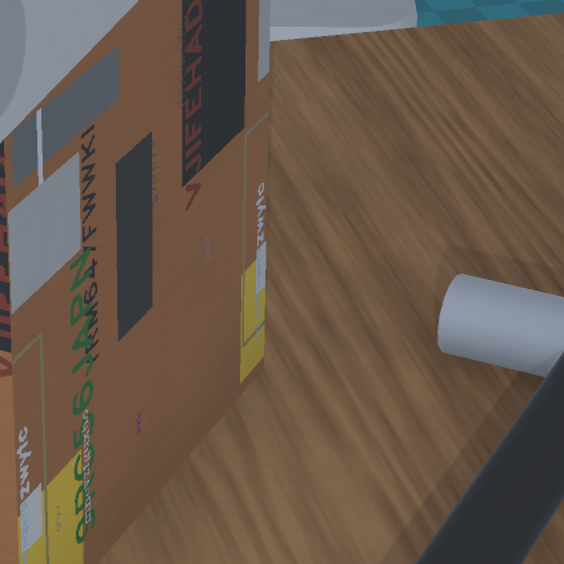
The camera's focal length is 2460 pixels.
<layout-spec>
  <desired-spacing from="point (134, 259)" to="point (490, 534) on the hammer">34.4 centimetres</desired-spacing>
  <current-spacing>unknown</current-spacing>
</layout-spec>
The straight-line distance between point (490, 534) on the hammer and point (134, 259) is 12.6 centimetres.
